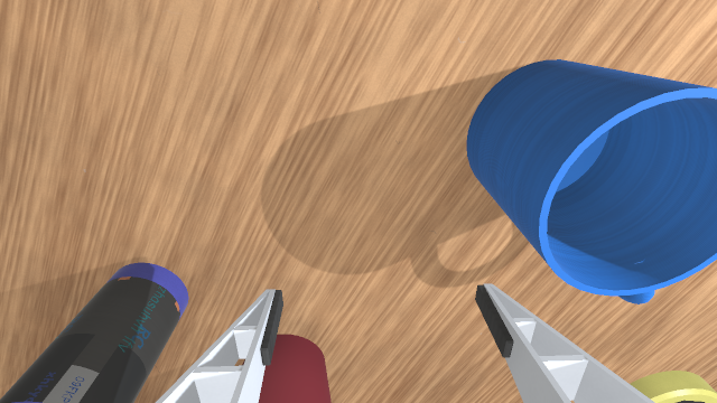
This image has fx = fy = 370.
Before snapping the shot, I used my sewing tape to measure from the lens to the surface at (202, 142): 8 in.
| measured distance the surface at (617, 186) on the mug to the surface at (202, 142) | 9 in |
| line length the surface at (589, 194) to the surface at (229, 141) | 8 in |
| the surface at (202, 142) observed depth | 8 in |
